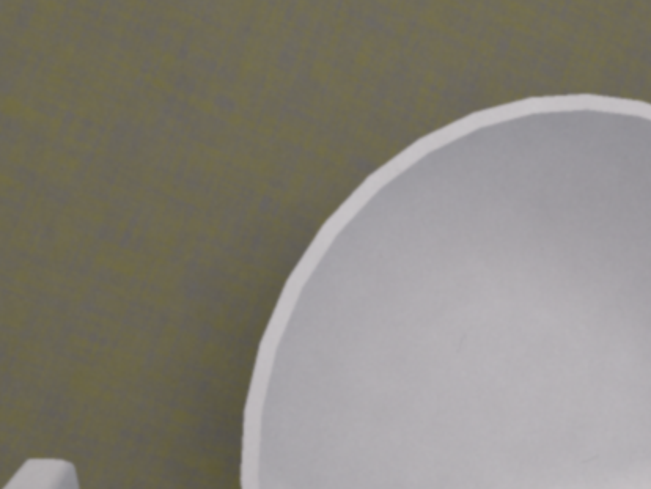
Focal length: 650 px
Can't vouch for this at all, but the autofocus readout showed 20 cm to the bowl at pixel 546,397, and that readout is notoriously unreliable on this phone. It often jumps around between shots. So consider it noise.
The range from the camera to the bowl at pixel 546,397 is 17 cm.
